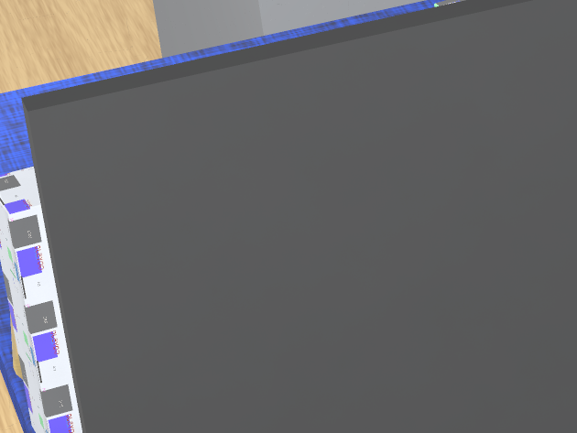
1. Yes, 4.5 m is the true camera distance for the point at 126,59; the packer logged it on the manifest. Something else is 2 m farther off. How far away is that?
6.5 m
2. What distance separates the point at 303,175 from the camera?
1.65 m
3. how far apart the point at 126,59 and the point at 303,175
2.86 m
